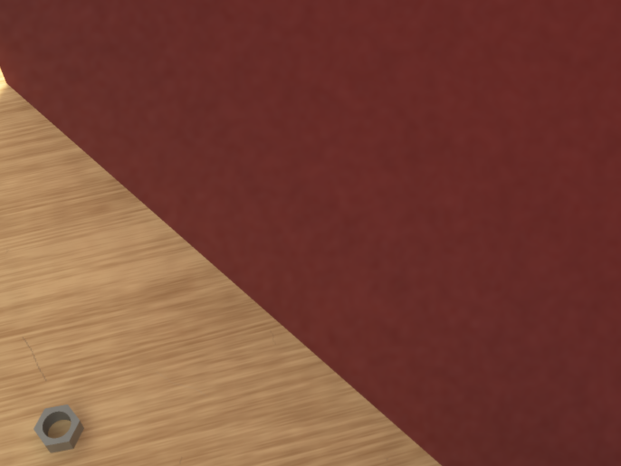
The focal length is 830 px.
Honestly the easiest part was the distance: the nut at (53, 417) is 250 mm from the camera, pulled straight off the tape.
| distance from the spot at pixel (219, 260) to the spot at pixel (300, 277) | 50 mm |
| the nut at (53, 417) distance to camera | 250 mm |
